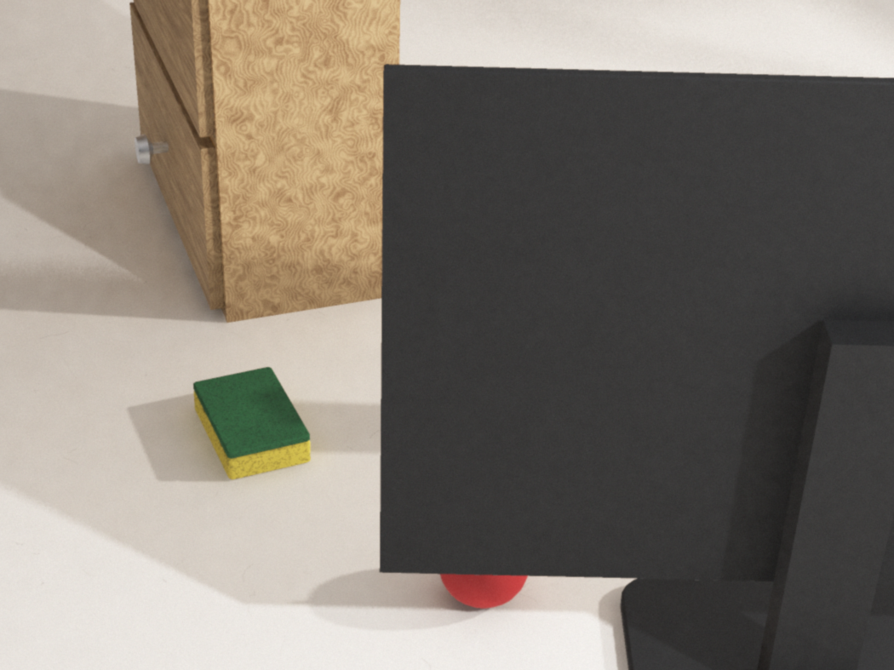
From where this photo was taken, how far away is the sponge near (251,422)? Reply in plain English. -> Around 1.21 m.
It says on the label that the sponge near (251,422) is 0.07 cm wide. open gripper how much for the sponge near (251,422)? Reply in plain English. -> That 0.07 cm doesn't fit this picture. I'd estimate 0.07 m.
